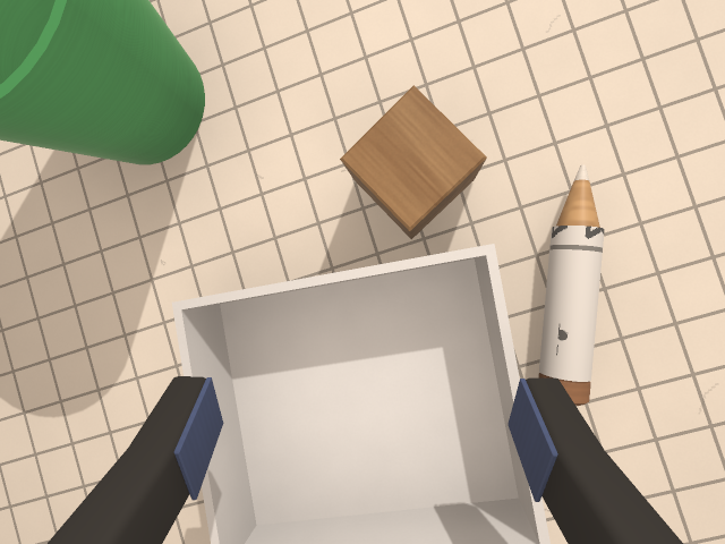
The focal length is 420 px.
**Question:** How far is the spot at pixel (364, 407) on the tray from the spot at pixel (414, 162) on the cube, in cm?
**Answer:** 9.7 cm

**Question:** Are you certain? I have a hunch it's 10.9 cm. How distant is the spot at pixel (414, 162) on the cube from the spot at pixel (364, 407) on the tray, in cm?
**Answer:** 9.7 cm

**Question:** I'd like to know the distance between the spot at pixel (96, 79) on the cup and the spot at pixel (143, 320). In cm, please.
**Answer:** 10.3 cm

